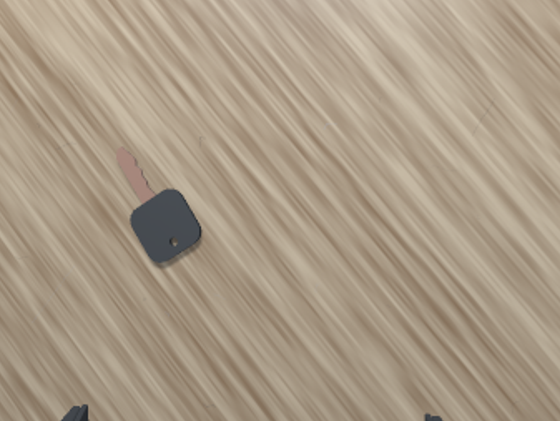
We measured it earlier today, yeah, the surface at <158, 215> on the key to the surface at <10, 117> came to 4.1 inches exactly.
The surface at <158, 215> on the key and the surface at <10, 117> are 4.1 inches apart.
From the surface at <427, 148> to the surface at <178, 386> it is 6.9 inches.
